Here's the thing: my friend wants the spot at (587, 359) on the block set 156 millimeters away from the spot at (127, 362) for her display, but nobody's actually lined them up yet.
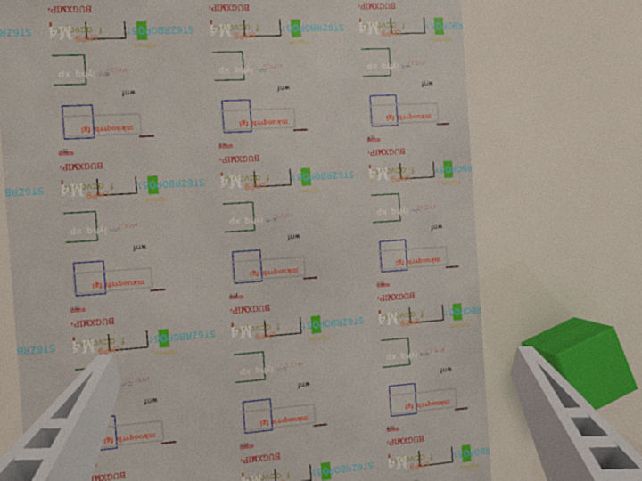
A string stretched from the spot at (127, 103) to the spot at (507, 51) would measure 180 millimeters.
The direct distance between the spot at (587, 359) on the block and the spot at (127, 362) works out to 201 millimeters.
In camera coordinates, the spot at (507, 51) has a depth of 254 millimeters.
